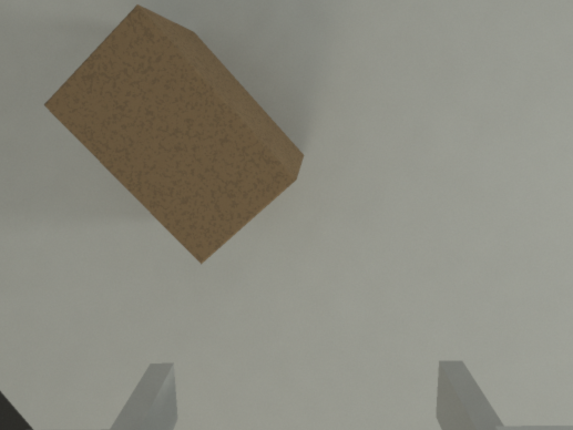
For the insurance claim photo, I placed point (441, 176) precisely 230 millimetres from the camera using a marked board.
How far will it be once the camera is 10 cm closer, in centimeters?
13
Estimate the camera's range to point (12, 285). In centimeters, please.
26
